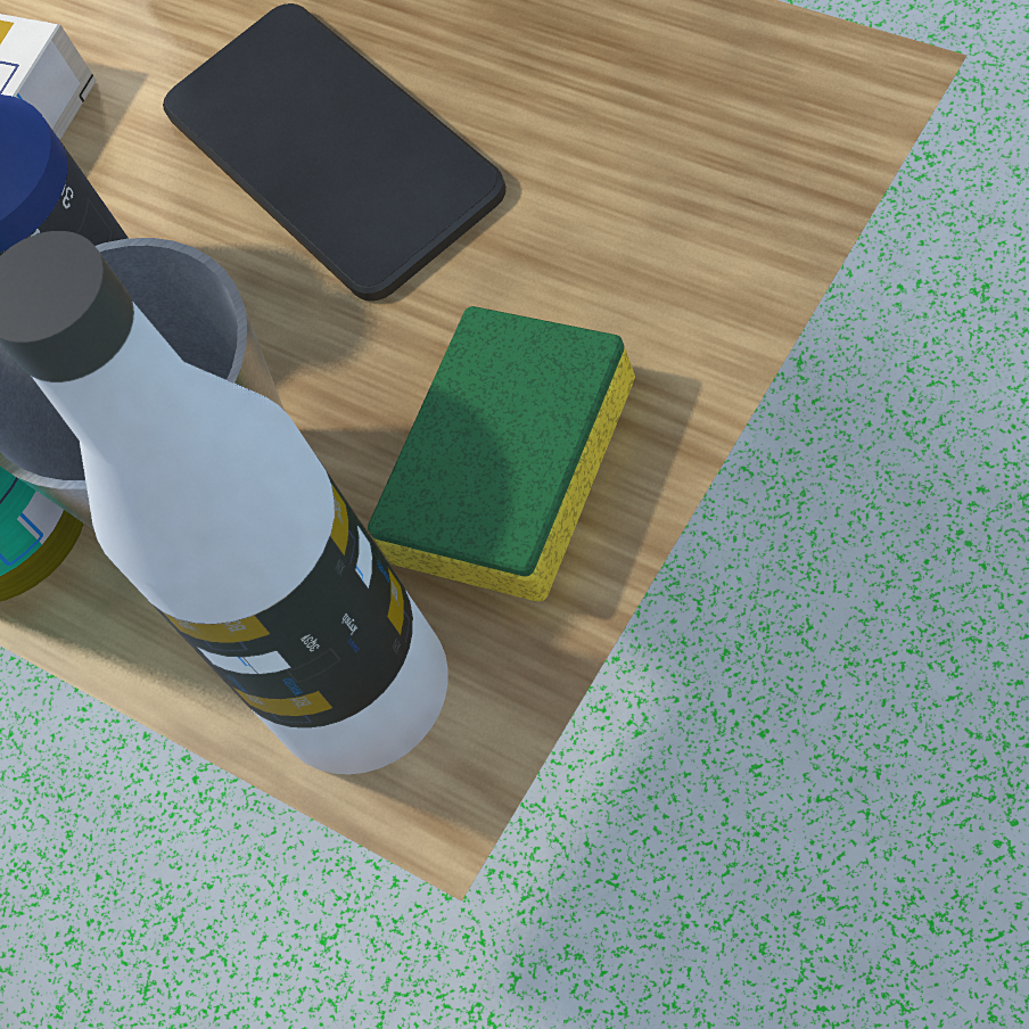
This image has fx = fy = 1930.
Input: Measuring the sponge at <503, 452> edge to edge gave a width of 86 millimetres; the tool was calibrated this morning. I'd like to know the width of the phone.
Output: The phone measures 98 millimetres across.
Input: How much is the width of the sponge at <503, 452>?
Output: The sponge at <503, 452> measures 86 millimetres across.
